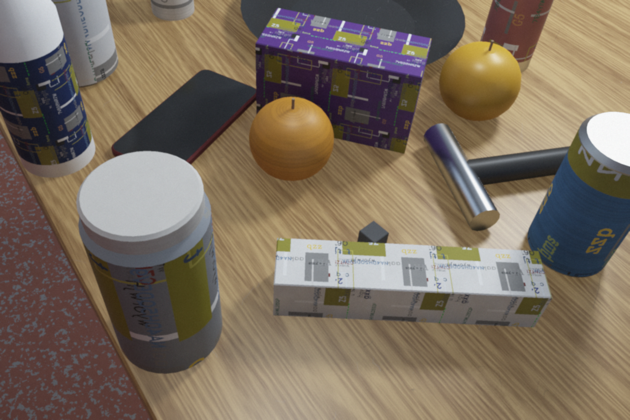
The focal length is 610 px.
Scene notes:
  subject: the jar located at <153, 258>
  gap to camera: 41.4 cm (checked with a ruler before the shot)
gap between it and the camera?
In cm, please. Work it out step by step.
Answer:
Depth = 41.4 cm (your figure)
So the depth is 41.4 cm.
